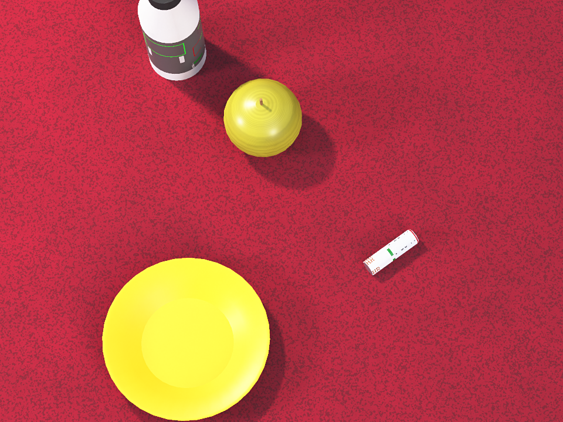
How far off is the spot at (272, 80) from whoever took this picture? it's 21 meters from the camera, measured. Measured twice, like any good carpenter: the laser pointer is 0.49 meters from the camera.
It looks closer to 1.52 meters, so I'd double-check that 21 meters.
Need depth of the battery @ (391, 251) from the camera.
1.45 meters
